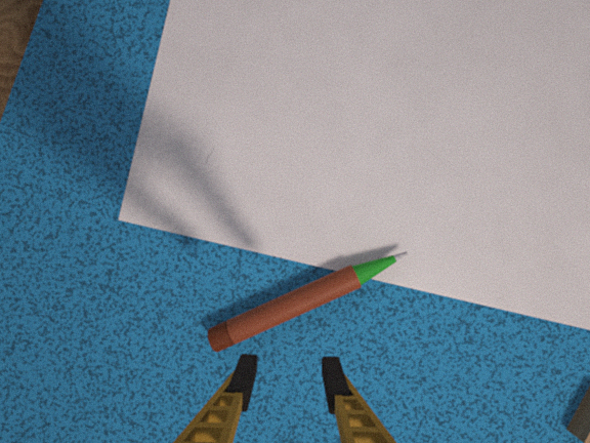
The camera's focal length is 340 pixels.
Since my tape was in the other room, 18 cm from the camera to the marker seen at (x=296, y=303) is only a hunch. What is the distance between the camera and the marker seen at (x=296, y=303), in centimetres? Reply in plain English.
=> Depth: 21.5 cm.
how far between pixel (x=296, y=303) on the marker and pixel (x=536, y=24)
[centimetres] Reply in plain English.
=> I'd say 24.7 cm.
